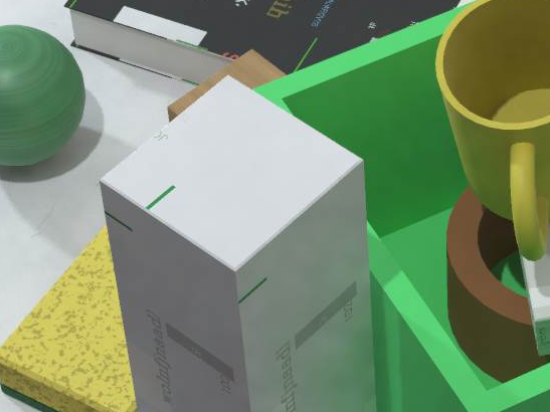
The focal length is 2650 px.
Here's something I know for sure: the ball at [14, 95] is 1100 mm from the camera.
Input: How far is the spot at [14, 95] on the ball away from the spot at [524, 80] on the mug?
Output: 217 mm
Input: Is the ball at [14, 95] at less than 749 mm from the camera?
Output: no
